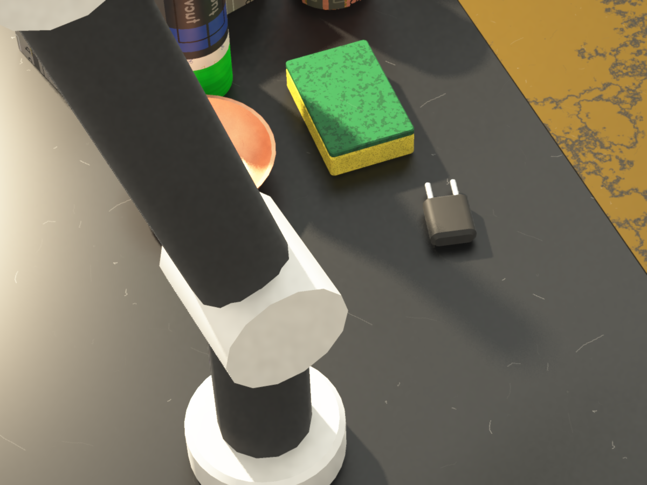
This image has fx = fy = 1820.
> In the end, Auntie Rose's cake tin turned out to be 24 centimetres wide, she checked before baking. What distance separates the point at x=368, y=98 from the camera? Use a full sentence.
The z-distance from the camera to the point at x=368, y=98 is 137.7 centimetres.
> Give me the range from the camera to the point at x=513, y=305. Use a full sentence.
The point at x=513, y=305 is at a depth of 128.5 centimetres.
